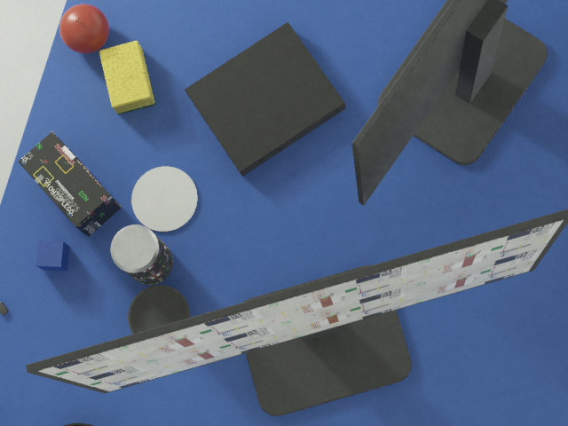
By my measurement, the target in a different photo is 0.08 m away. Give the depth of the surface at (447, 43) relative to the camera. 1.49 m.
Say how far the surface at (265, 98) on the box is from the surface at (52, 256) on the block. 0.38 m.
